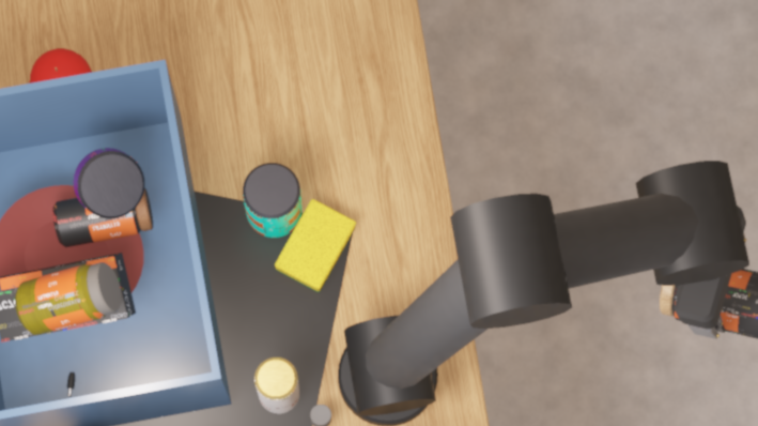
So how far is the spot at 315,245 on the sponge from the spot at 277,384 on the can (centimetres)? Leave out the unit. 23
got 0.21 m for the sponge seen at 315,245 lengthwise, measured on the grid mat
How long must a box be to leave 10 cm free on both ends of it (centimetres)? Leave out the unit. 41
